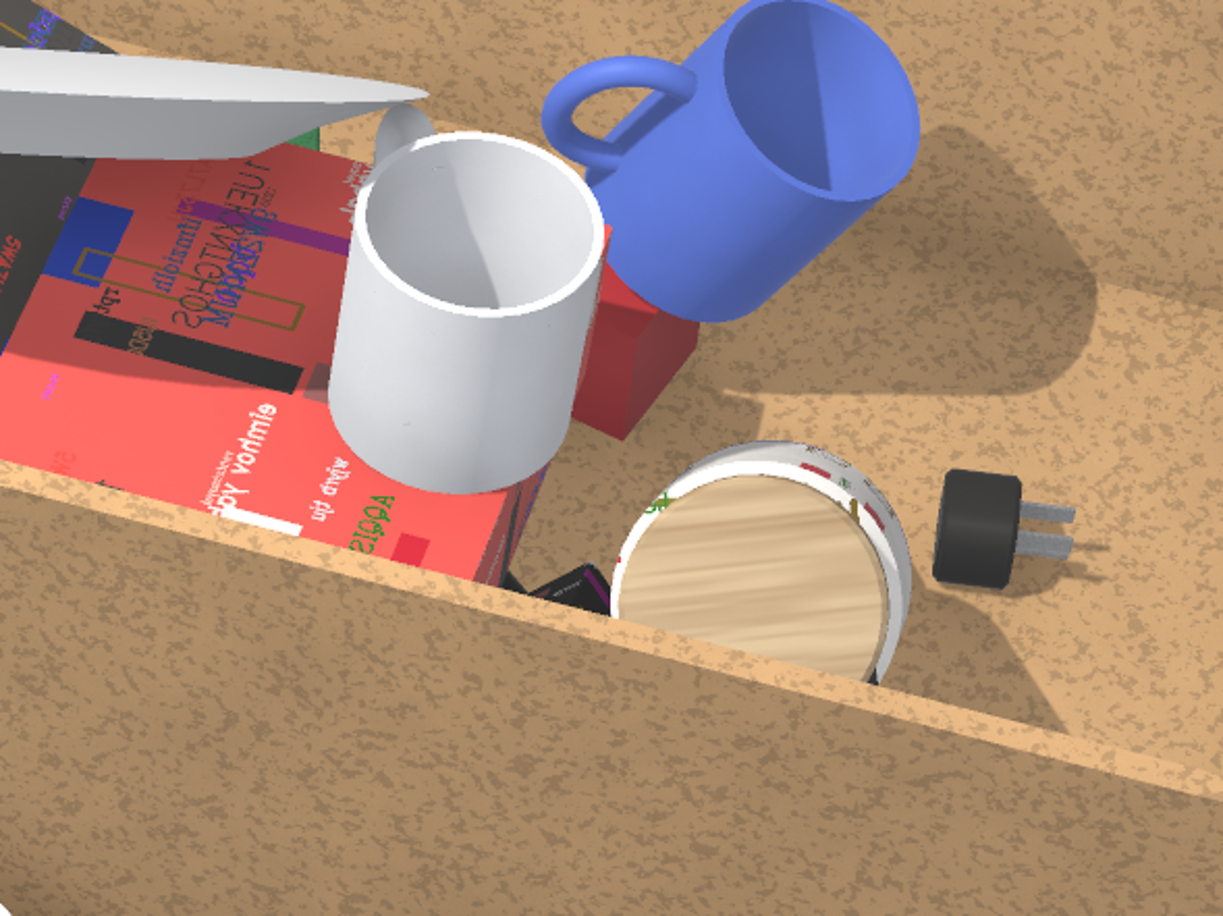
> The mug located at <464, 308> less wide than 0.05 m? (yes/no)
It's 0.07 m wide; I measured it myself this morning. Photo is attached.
no
